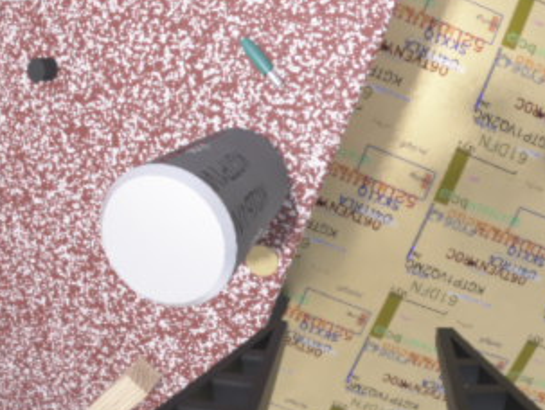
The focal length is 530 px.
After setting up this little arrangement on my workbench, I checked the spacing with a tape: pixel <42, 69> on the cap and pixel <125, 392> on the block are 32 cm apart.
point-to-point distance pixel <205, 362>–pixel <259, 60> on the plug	30 cm
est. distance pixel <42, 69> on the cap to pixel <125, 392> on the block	32 cm
